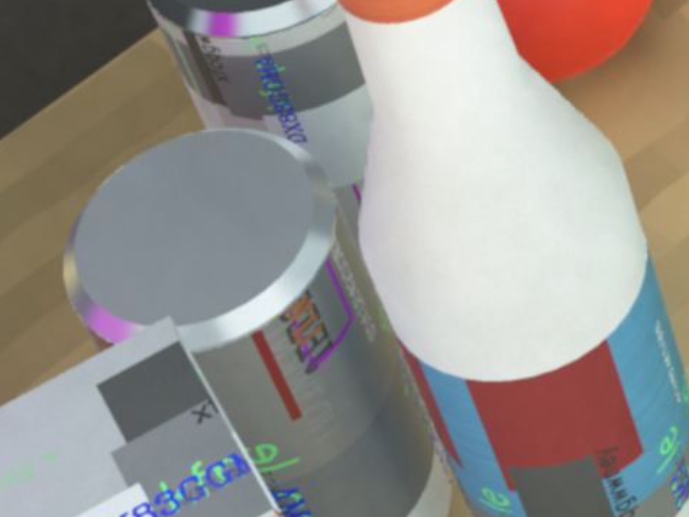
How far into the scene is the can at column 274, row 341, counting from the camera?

0.66 m

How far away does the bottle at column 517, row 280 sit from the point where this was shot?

0.608 m

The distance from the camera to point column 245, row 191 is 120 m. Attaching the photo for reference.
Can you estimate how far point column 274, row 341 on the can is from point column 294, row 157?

0.046 m

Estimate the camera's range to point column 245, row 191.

120 m can't be right. It looks like about 0.675 m.

